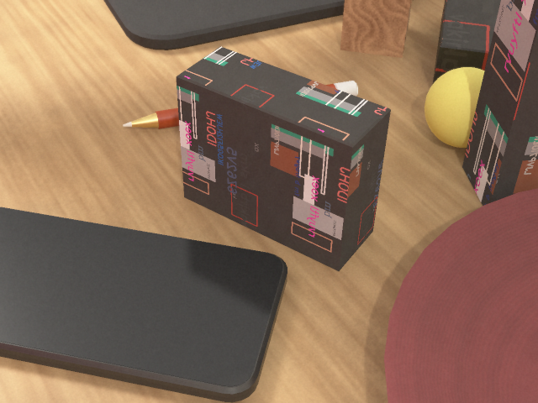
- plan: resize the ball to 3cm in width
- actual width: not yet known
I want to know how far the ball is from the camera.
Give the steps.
True size ≈ 2.5 cm
Opposite edges: (426, 98), (475, 109)
Size in pixels = sqrt((475 - 426)^2 + (109 - 98)^2) = 50 px
Focal length ≈ 770 px
Depth = focal length * true size / size in pixels = 770 * 2.5 / 50 = 38.5 cm
